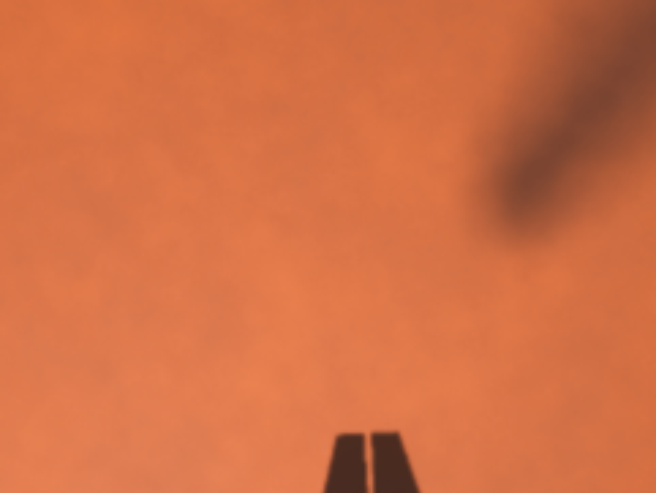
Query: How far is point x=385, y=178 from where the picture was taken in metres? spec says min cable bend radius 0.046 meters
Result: 0.174 meters
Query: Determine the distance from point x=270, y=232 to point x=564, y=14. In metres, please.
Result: 0.07 meters
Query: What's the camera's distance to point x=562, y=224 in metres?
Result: 0.17 meters
